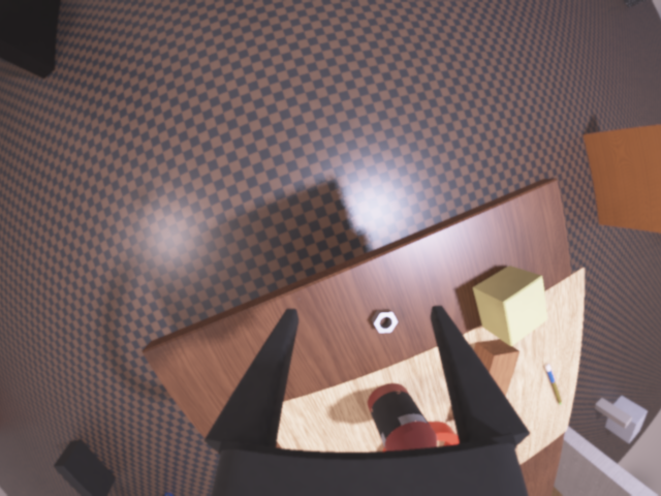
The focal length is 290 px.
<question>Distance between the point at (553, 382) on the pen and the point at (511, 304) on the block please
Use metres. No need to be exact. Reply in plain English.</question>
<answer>Looks like 0.24 m.</answer>
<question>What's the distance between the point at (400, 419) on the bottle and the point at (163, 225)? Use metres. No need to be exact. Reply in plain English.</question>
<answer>About 0.85 m, straight-line.</answer>
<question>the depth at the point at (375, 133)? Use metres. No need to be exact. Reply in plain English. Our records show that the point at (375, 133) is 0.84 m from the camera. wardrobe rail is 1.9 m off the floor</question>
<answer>That's 0.84 m.</answer>
